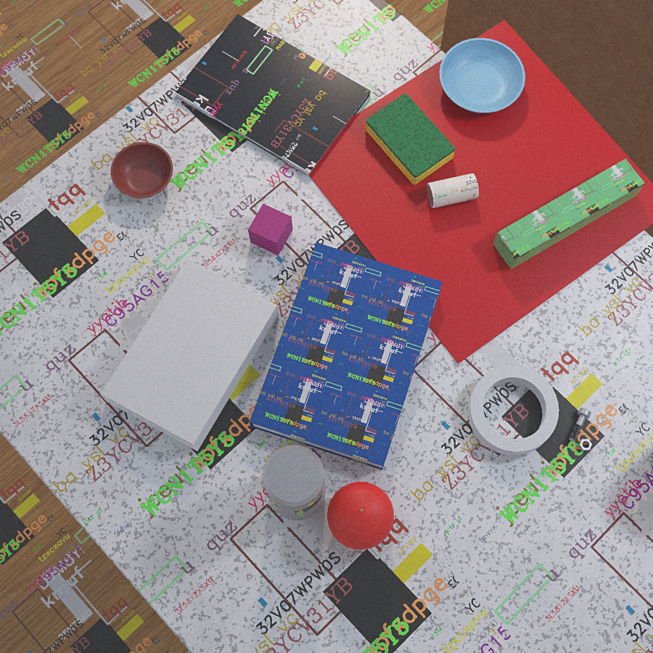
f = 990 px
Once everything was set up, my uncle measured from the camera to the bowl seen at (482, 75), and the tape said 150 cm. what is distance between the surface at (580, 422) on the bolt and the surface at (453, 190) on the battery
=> 37 cm
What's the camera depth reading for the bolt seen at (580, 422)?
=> 132.7 cm
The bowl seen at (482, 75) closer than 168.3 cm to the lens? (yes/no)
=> Yes
